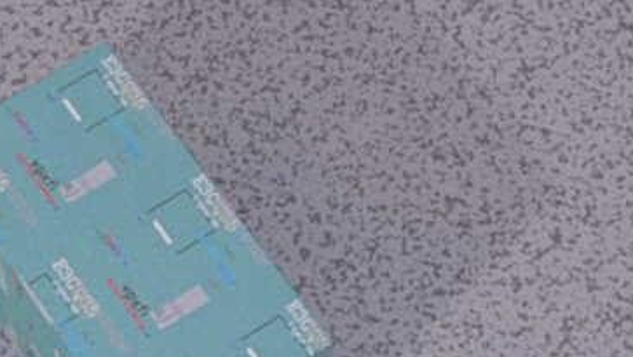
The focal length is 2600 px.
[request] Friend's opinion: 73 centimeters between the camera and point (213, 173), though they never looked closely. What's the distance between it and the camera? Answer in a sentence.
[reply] Point (213, 173) sits about 90.4 centimeters away.
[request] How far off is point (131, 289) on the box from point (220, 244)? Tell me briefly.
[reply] Roughly 3.1 centimeters in a straight line.
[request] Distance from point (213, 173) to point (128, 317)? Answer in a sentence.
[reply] It comes to 12.3 centimeters.
